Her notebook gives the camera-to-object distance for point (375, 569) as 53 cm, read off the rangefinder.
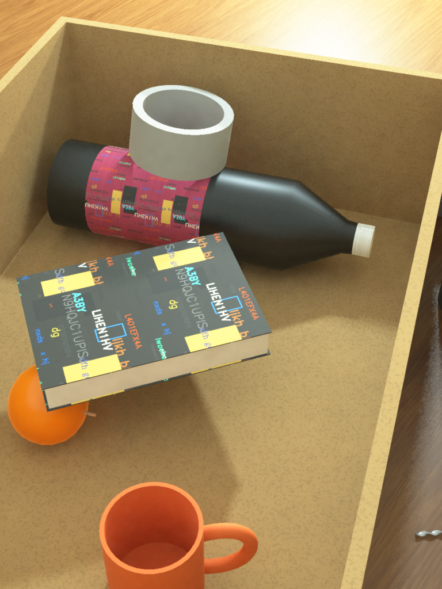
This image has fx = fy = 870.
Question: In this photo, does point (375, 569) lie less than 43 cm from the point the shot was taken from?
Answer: nope

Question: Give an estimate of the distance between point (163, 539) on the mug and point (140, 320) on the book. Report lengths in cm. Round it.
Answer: 14 cm

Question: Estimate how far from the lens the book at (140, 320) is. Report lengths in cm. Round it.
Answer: 57 cm

